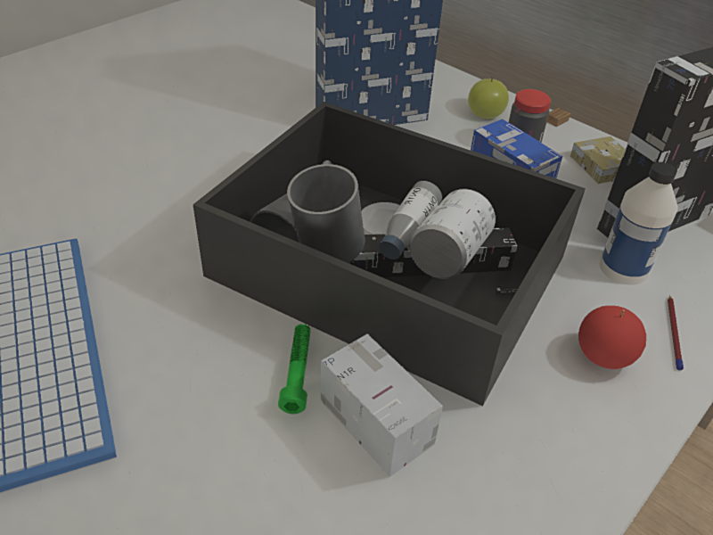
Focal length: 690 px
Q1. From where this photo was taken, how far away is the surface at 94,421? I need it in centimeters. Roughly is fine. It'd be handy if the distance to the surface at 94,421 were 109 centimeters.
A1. 73

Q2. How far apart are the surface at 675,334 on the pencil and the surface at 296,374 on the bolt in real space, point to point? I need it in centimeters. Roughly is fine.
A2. 48

